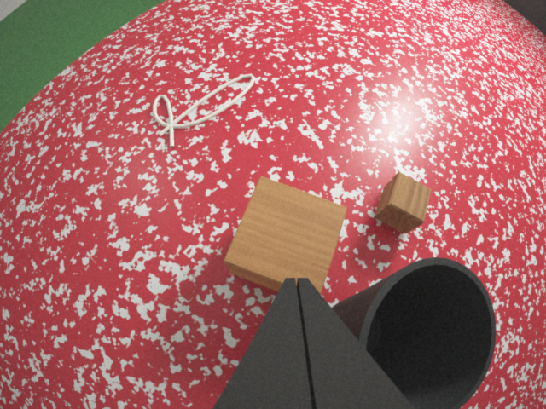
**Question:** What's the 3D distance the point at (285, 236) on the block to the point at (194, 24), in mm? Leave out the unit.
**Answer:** 306

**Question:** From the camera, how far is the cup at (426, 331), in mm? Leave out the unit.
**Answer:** 130

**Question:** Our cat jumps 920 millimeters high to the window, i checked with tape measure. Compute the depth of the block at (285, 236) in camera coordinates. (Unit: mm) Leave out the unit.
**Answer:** 149

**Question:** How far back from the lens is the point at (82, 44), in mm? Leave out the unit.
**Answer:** 1464

